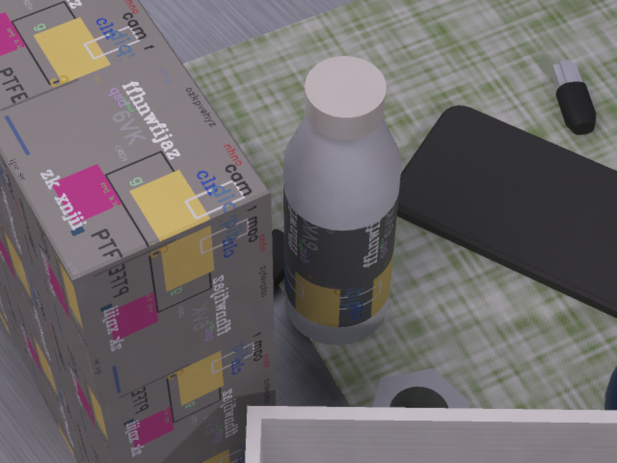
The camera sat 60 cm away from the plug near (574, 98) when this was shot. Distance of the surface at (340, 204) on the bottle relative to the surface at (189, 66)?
17.4 cm
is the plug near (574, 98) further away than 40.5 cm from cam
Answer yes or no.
yes
